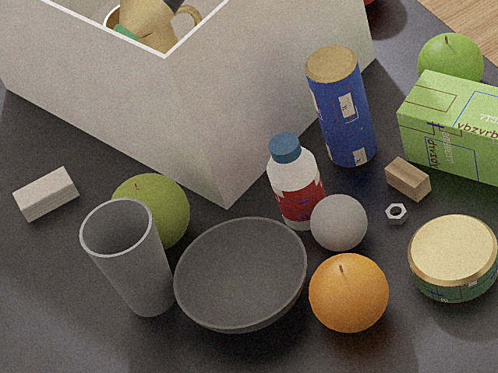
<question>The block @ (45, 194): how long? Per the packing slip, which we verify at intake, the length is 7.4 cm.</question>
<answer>It's 7.4 cm.</answer>
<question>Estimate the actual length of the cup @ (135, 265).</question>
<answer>It's 14.9 cm long.</answer>
